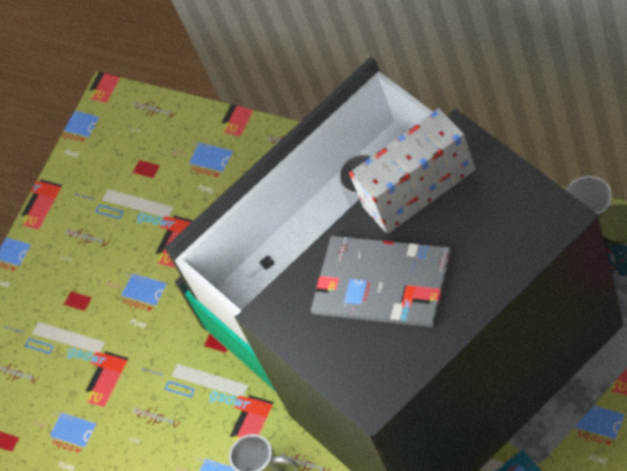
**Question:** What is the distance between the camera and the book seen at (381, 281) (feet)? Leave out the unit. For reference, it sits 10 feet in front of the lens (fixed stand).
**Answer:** 10

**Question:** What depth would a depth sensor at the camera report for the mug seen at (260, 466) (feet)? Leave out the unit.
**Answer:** 10.9

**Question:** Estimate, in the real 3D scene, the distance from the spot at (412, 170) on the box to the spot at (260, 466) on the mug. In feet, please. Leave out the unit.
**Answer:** 1.9

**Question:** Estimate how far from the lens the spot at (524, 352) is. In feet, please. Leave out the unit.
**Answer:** 10.2

